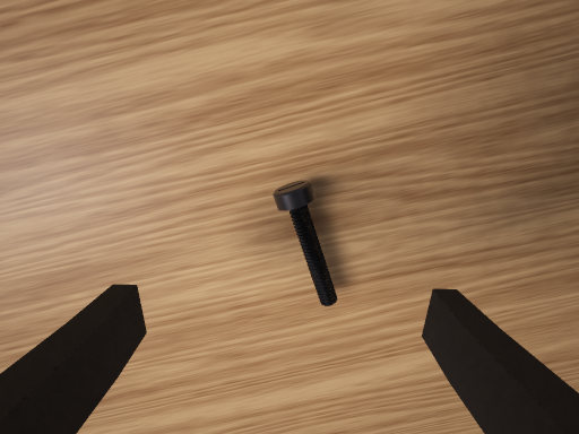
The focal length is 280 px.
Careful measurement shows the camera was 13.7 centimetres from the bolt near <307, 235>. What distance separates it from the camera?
13.7 centimetres
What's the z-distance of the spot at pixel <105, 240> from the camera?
14.7 centimetres
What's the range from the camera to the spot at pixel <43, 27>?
11.6 centimetres
